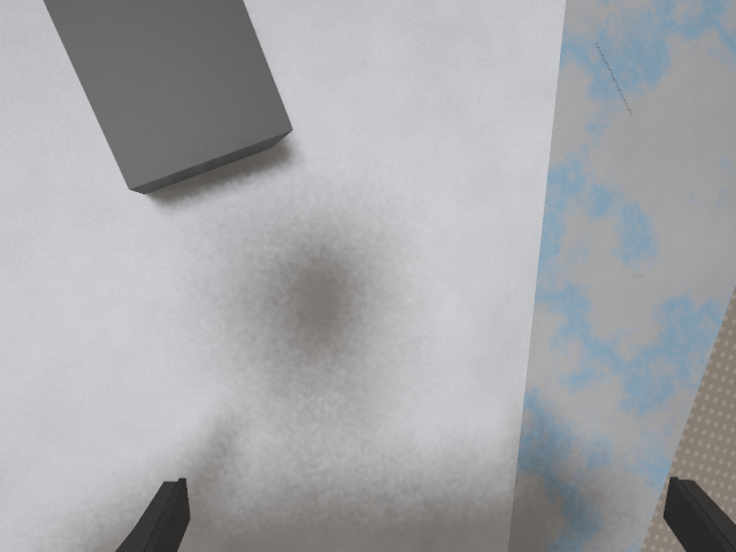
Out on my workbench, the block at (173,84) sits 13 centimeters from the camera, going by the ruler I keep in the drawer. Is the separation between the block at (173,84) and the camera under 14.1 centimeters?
Yes.

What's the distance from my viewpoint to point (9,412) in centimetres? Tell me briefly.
It's 16.6 centimeters away.

